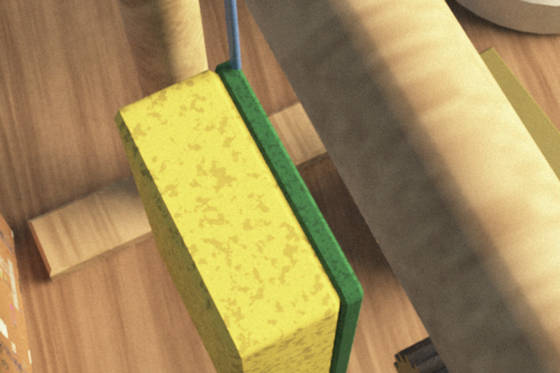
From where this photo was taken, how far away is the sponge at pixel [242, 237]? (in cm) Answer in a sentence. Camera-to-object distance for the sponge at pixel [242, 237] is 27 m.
I think there's been a mix-up: it looks like 27 cm, not 27 m.
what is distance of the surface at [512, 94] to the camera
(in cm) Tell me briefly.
47 cm, roughly.
